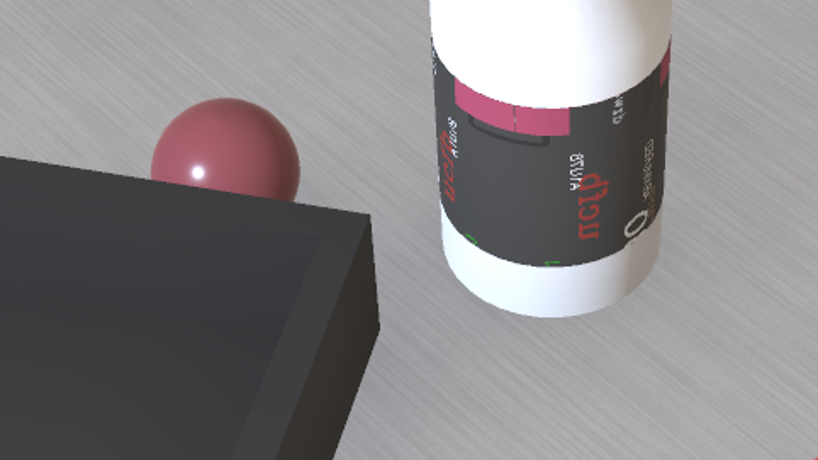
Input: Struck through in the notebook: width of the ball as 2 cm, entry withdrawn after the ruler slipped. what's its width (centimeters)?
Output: 2.7 cm
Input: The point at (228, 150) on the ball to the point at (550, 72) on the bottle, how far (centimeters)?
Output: 7.7 cm
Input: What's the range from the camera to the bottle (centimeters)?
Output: 38 cm
